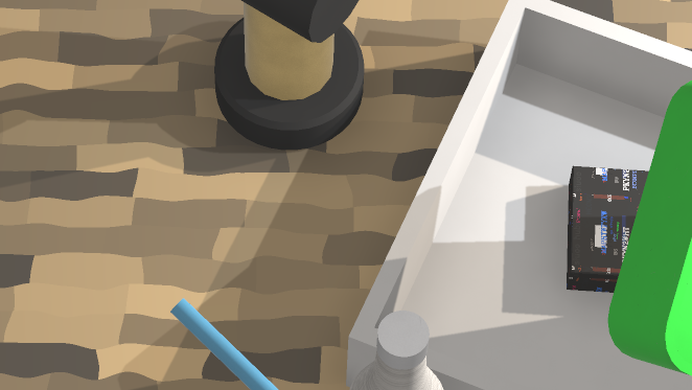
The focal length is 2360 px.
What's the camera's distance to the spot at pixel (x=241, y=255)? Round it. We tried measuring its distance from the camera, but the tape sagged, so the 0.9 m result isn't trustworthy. 1.6 m
